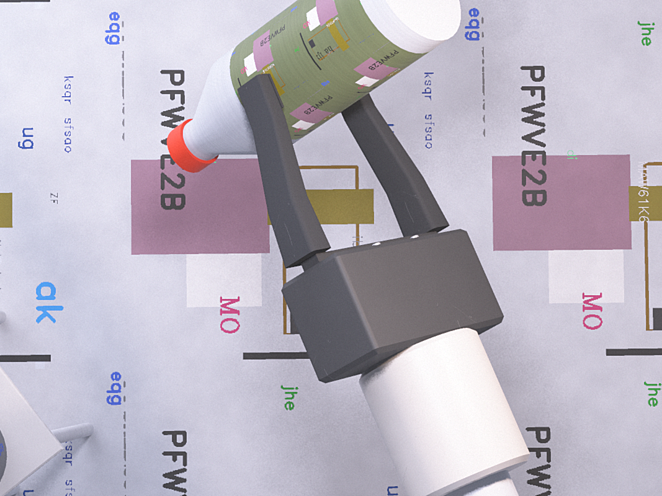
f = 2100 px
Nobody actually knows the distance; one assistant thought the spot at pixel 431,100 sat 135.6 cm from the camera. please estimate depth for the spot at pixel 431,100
Roughly 158 cm

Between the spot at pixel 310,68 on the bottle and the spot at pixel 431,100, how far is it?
Roughly 43.5 cm

